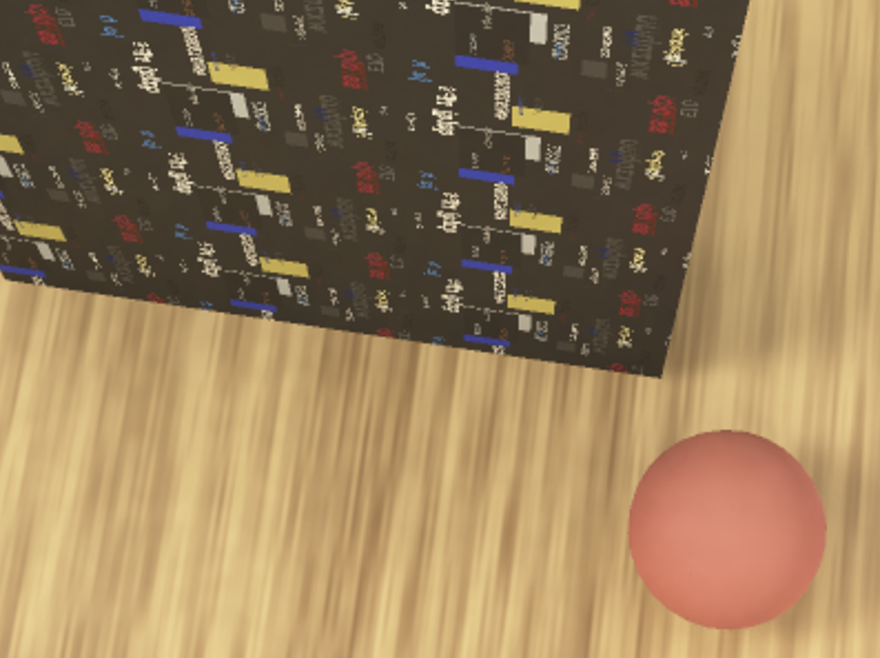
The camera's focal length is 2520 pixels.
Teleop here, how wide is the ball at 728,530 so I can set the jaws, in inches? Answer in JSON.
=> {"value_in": 2.2}
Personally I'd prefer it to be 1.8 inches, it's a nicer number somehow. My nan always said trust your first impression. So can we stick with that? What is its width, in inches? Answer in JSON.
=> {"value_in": 2.2}
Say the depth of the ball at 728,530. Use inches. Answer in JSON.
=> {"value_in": 27.4}
